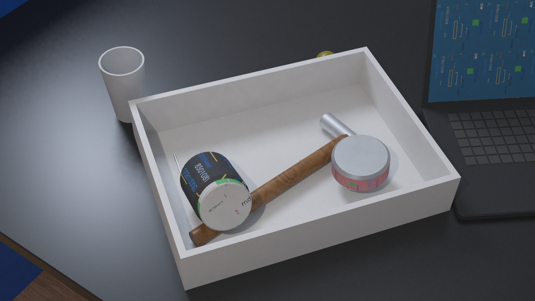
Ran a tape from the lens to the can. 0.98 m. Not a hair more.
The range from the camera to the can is 0.98 m.
